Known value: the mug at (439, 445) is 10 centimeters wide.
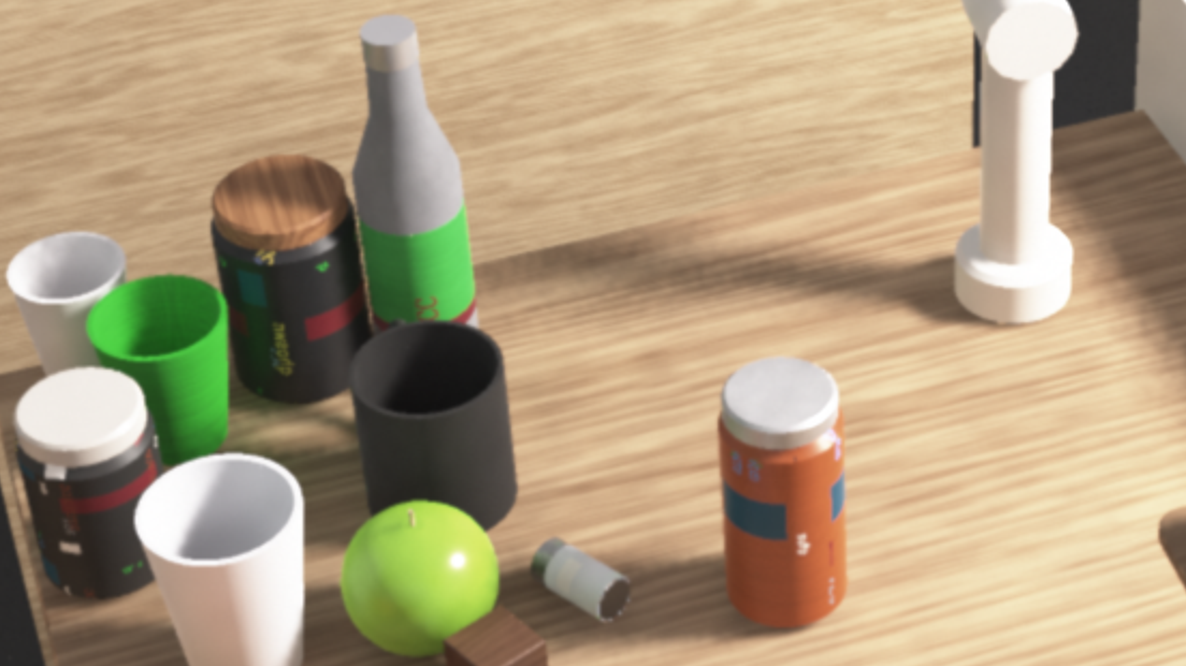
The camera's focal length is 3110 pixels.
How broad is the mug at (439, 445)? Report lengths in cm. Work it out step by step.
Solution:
Real size = 10.0 cm (from the question)
There's nothing to calculate: the width is 10.0 cm.
